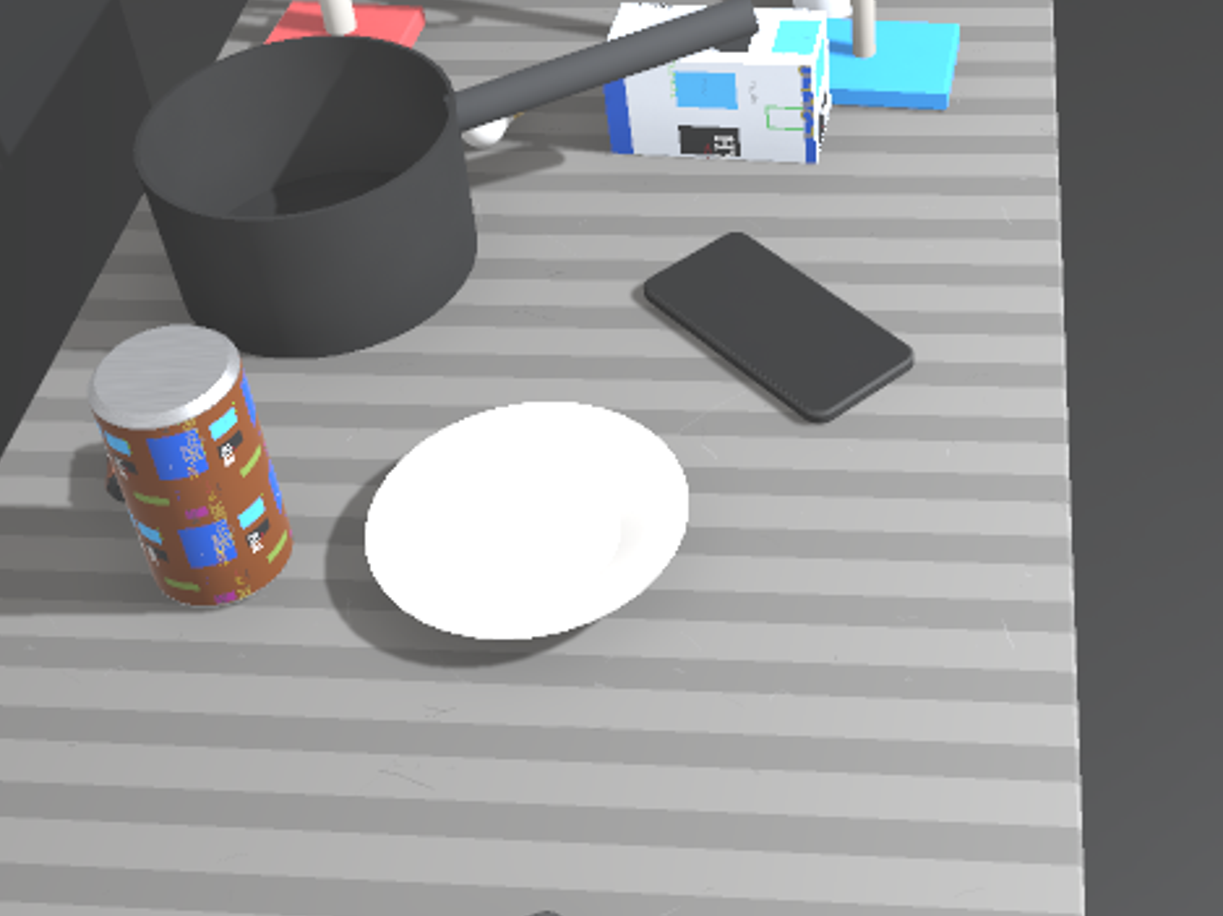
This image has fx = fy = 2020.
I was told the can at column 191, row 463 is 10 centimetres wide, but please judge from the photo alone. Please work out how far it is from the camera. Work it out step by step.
True size ≈ 6.4 cm
Edges: (121, 489), (264, 441)
Size in the image = √((264 − 121)² + (489 − 441)²) = 151 px
Distance from the camera = focal length × true size ÷ size in the image = 2020 × 6.4 ÷ 151 = 85.6 cm
